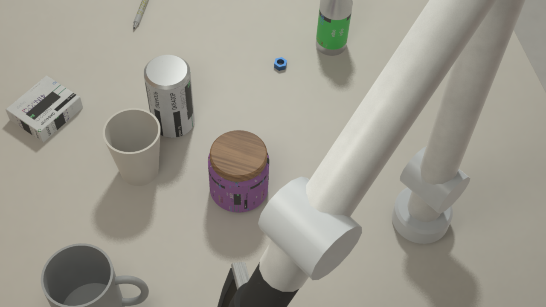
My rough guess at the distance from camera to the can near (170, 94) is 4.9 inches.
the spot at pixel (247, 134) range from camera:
41.6 inches.
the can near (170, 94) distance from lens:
42.4 inches.
